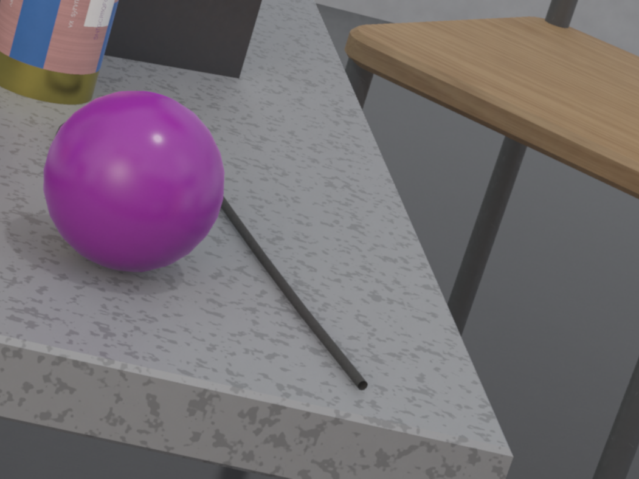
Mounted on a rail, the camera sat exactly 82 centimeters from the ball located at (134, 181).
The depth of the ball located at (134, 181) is 82 centimeters.
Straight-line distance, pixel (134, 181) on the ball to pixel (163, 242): 3.1 centimeters.
